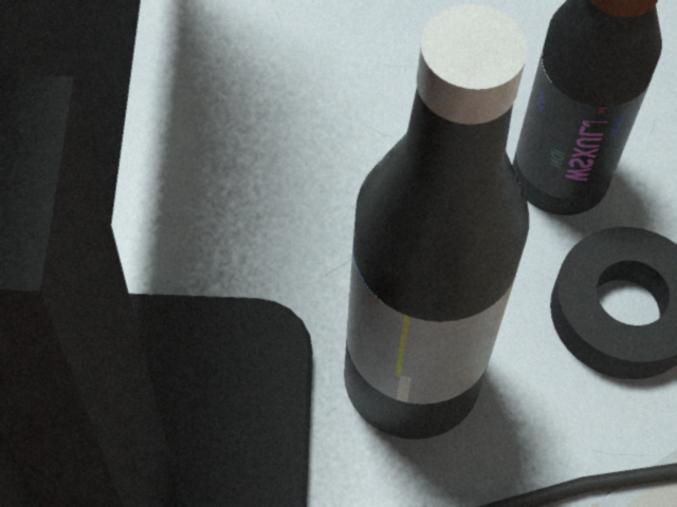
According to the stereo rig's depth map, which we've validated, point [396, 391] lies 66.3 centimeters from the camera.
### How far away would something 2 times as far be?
132.6 centimeters

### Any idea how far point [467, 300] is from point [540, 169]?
20.9 centimeters

